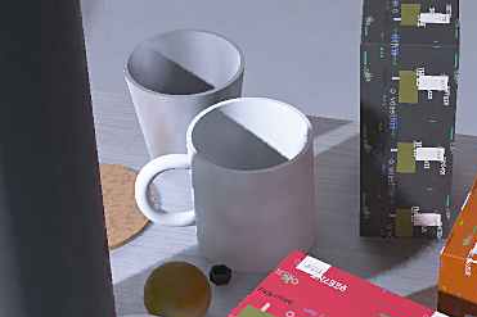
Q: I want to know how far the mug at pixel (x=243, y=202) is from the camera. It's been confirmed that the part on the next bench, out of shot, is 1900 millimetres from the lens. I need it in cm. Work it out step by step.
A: Physical size ≈ 11.4 cm
Edges: (135, 184), (313, 184)
Size in pixels = 313 - 135 = 178 px
Focal length ≈ 1470 px
Depth = focal length × physical size / size in pixels = 1470 × 11.4 / 178 = 94.1 cm
